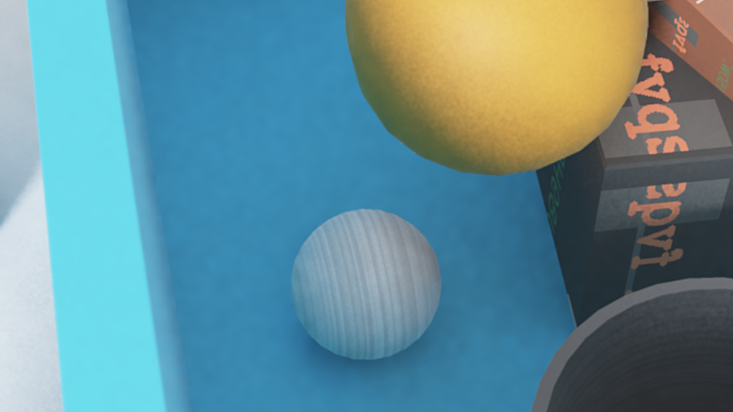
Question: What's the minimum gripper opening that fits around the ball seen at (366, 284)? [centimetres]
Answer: 3.9 centimeters

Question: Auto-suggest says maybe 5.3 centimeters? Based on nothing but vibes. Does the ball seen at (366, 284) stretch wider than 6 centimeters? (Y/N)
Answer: N

